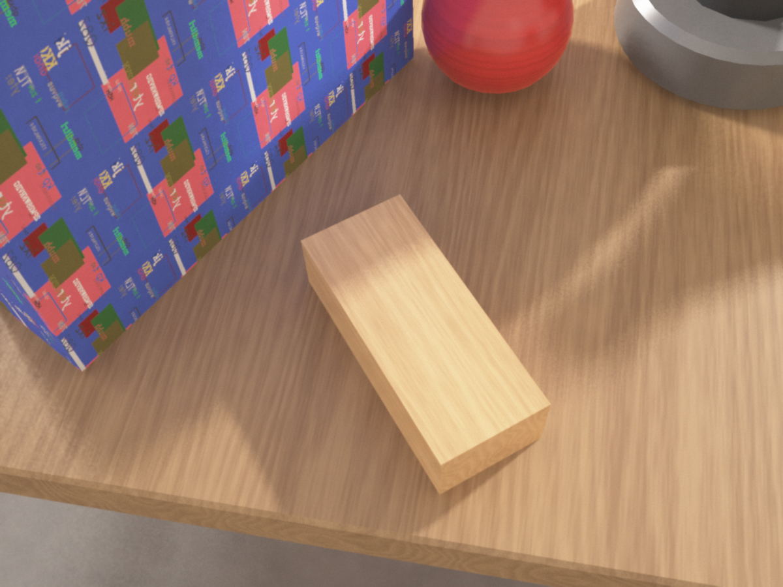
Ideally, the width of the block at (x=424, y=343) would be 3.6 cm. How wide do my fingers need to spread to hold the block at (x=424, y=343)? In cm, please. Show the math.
Depth ≈ 33.6 cm
Edges: (365, 372), (478, 304)
Size in the image = √((478 − 365)² + (372 − 304)²) = 132 px
Focal length ≈ 920 px
Real size = depth × size in the image / focal length = 33.6 × 132 / 920 = 4.8 cm
